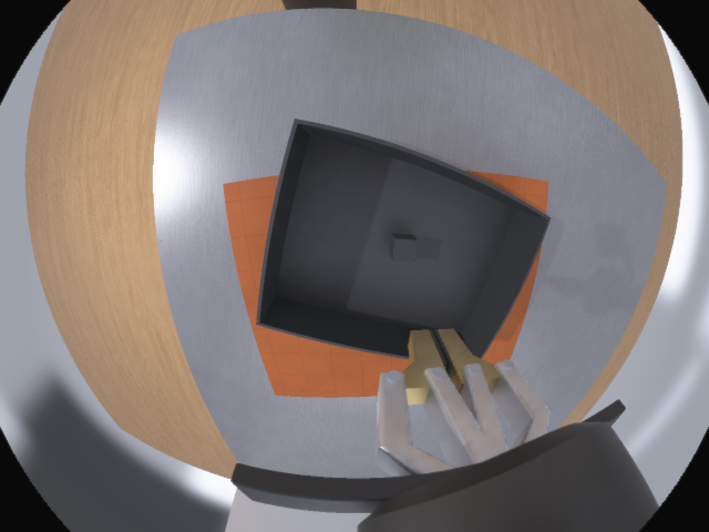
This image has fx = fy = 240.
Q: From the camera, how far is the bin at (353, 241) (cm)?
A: 21.2
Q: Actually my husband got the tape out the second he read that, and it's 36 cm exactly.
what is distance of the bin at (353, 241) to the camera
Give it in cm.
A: 36
